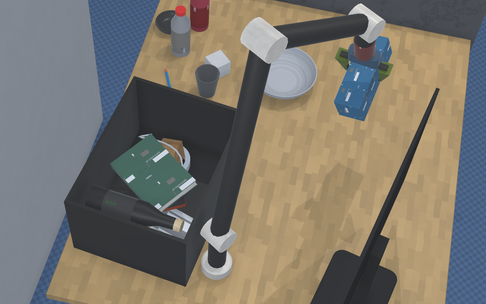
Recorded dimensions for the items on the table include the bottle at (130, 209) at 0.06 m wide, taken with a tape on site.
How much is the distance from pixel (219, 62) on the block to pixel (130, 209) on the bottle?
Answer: 0.71 m
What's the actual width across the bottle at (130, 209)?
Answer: 0.06 m
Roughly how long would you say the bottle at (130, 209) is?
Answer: 0.26 m
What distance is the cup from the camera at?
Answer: 2.77 m
